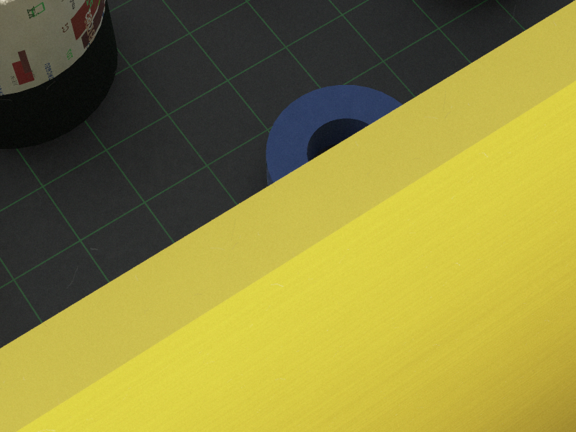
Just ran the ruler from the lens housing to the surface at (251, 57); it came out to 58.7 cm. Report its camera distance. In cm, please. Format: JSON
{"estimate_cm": 58.7}
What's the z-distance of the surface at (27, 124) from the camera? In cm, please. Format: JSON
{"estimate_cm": 55}
